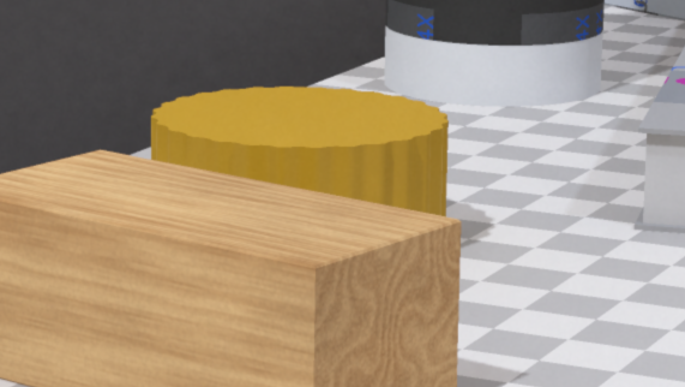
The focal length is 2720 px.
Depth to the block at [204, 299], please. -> 41 cm
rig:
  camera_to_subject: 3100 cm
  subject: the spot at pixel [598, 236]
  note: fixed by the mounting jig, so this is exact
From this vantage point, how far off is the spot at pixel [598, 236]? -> About 53.8 cm, going by the photo. Is 3100 cm a typo?
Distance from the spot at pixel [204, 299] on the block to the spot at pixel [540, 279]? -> 11.1 cm
